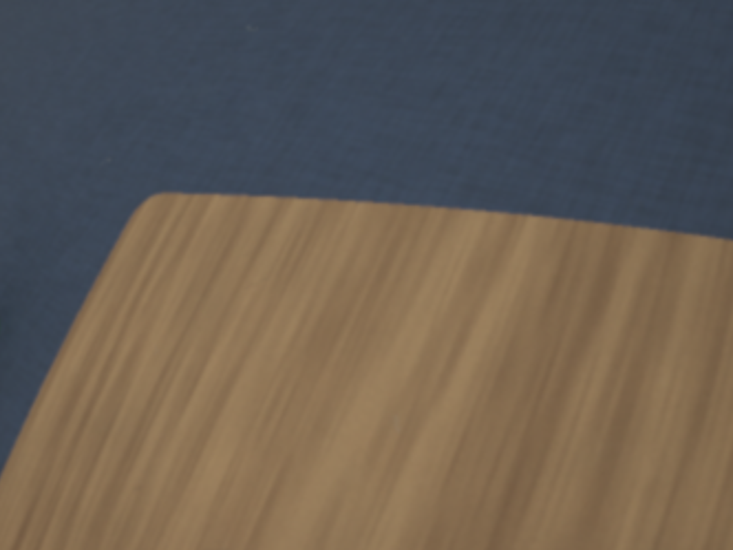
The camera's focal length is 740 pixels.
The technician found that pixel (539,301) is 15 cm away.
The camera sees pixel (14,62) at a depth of 42.6 cm.
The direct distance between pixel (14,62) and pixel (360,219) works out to 35 cm.
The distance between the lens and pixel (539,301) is 15 cm.
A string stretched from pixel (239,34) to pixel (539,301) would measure 18.6 cm.
